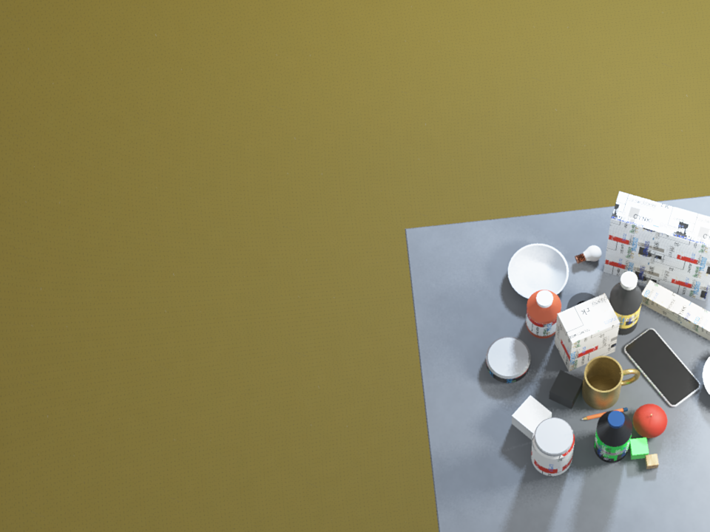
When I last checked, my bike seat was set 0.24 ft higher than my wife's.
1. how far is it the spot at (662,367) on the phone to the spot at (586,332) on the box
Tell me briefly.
Just about 0.7 ft.
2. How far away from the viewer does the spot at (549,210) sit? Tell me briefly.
Estimated at 17.9 ft.
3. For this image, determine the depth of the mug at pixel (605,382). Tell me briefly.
14.6 ft from the camera.
